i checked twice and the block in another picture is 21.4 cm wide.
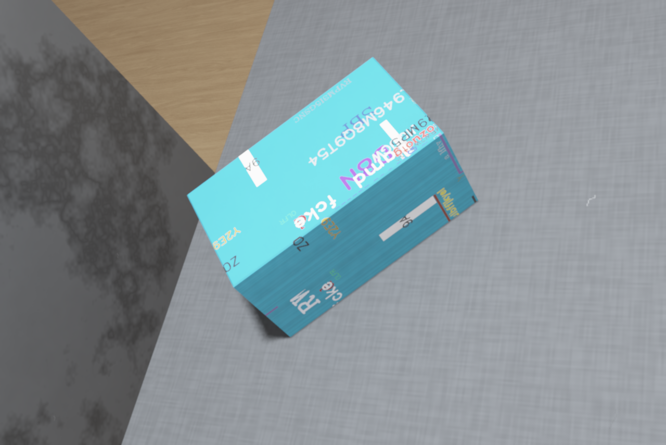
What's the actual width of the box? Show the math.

Distance from the camera ≈ 40.8 cm
Opposite edges: (228, 275), (433, 122)
Span in the image = √((433 - 228)² + (275 - 122)²) = 256 px
Focal length ≈ 790 px
True span = distance from the camera · span in the image / focal length = 40.8 · 256 / 790 = 13.2 cm
